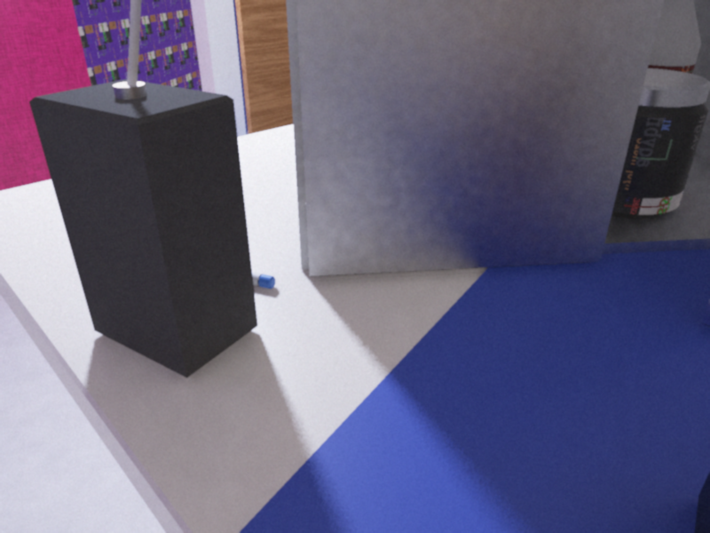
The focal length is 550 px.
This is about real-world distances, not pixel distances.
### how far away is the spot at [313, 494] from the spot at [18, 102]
~2209 mm

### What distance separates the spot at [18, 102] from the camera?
Maybe 1959 mm.

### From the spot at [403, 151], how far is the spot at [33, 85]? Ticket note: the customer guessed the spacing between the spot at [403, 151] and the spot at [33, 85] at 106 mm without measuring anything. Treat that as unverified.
Around 2107 mm, point to point.

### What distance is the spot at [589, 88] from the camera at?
I'd estimate 318 mm.

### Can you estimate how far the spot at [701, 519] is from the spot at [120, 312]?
268 mm or so.

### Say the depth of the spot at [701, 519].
About 195 mm.

